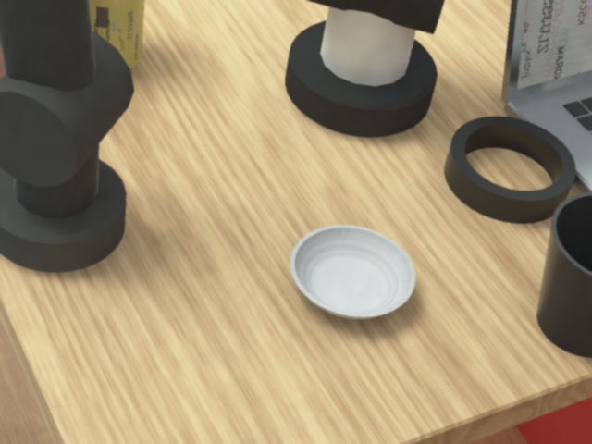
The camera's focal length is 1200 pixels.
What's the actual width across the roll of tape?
3.7 inches
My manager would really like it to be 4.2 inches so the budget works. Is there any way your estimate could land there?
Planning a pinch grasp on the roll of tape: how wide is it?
3.7 inches
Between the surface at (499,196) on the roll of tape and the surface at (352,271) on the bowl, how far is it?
5.2 inches
